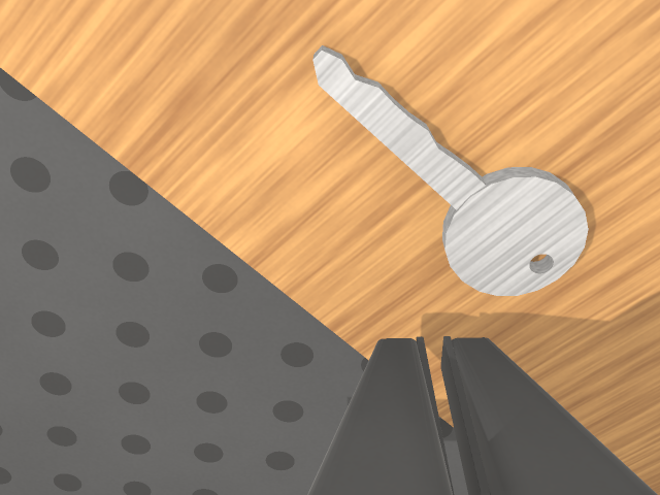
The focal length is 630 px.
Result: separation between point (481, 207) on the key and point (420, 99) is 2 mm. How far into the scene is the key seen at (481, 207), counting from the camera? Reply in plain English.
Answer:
Roughly 10.1 centimetres from the viewpoint.
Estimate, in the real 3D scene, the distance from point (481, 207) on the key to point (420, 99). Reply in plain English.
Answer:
It looks closer to 2 centimetres, so I'd double-check that 2 mm.
